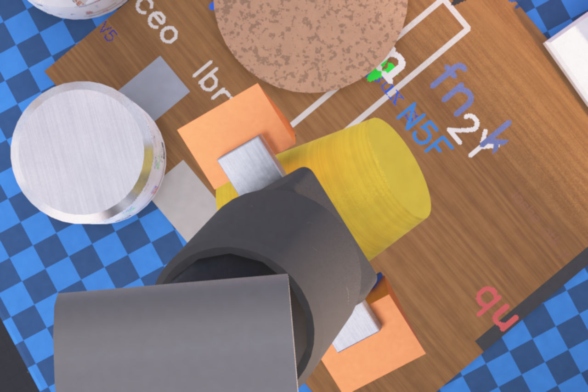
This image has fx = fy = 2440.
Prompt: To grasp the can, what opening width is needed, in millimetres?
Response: 66 millimeters or so.

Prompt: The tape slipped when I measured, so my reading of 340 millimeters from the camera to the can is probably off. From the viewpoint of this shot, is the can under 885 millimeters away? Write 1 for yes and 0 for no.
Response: 0

